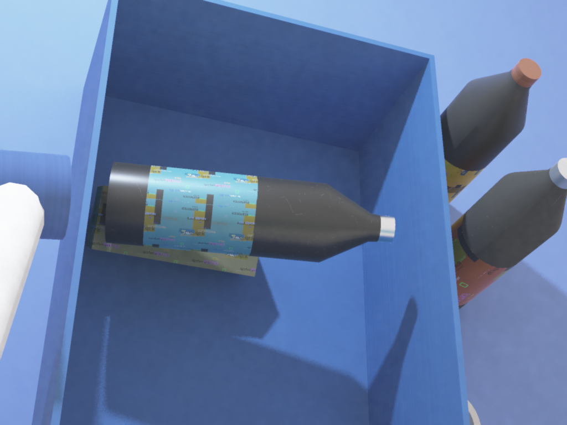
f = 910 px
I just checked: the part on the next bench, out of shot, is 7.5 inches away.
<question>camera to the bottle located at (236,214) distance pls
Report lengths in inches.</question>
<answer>37.7 inches</answer>
